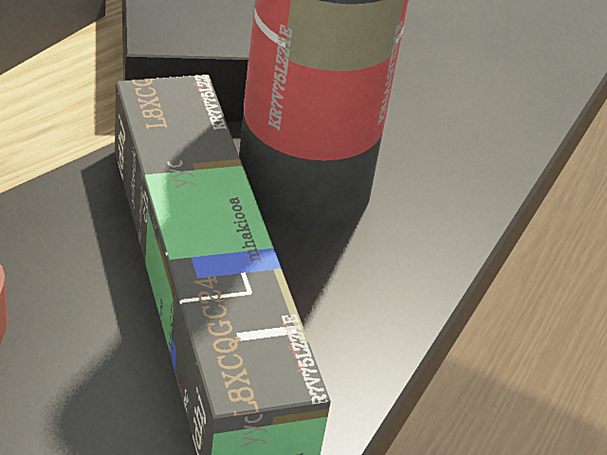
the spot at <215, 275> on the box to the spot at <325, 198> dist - 8.7 cm.
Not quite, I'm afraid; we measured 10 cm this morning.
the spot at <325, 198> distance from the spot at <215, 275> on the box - 10 cm.
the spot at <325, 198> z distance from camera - 63.4 cm.
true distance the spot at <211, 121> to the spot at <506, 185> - 16.6 cm.
